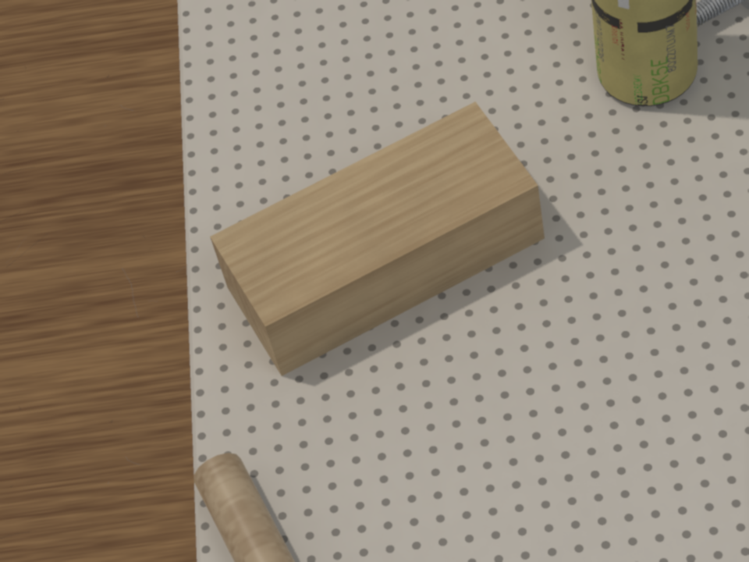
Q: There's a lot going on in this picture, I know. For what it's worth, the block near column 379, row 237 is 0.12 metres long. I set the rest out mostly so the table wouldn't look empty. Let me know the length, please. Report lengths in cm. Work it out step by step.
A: Physical span = 12.0 cm (your figure)
No estimate is needed, so the answer is 12.0 cm.
